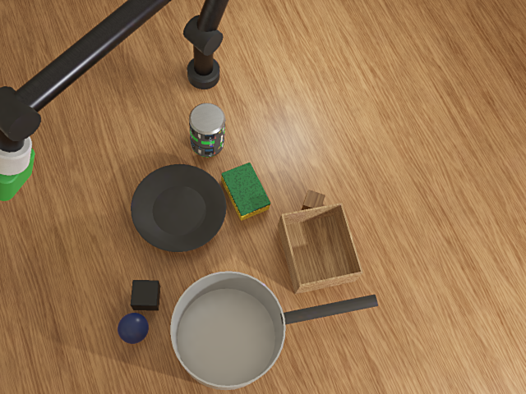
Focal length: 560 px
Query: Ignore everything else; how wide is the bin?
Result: My estimate is 14 centimetres.
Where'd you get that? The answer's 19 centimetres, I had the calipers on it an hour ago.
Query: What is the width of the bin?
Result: 19 centimetres wide.
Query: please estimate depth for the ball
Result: 139.2 centimetres from the camera.
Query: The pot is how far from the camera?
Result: It's 148.5 centimetres away.
